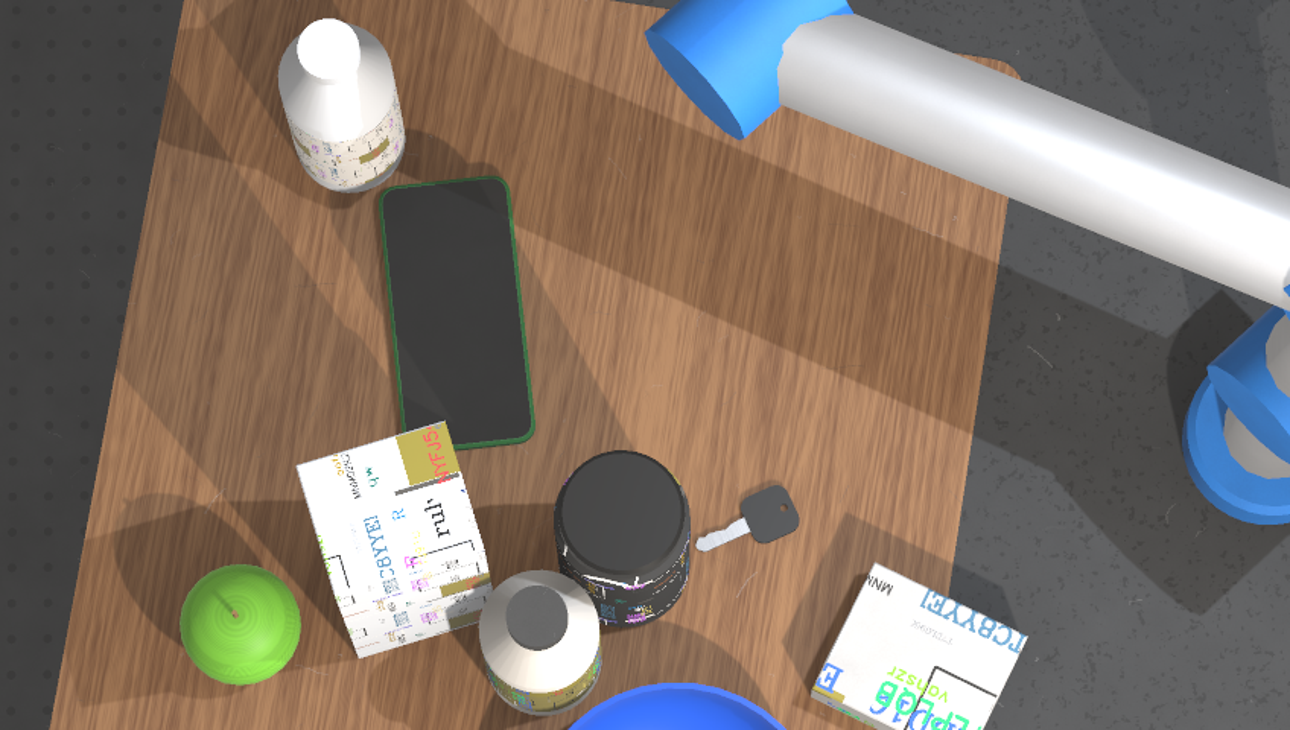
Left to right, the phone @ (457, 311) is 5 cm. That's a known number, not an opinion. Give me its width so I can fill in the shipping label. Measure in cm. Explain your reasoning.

Physical span = 5.0 cm (your figure)
Answer: 5.0 cm
